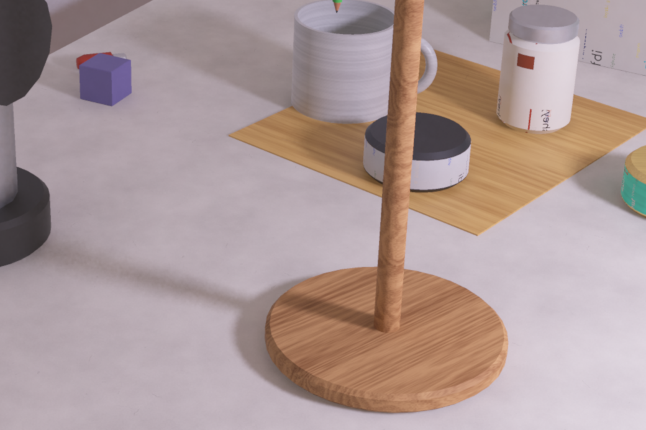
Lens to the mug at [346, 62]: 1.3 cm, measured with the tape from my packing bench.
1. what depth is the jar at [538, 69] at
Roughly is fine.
1.2 m
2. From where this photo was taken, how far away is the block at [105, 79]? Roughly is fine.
1.3 m
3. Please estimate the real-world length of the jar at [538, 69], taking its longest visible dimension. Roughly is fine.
0.1 m
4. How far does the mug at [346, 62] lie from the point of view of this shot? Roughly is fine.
I think there's been a mix-up: it looks like 1.3 m, not 1.3 cm.
